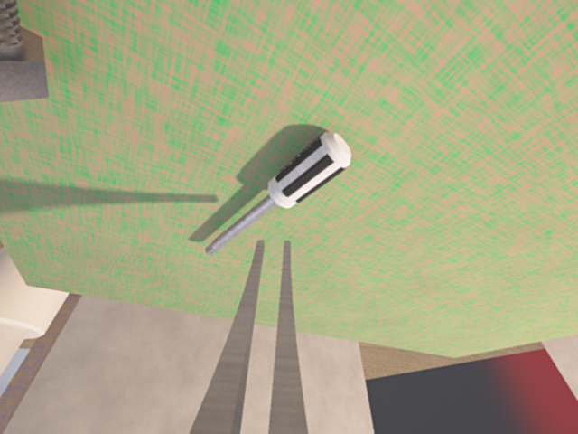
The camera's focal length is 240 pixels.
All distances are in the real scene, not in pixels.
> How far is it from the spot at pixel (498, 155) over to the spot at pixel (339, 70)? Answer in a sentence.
I'd say 97 mm.
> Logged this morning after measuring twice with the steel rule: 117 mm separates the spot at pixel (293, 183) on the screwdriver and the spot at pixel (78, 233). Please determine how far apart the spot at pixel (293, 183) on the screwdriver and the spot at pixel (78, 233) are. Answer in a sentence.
It comes to 117 mm.
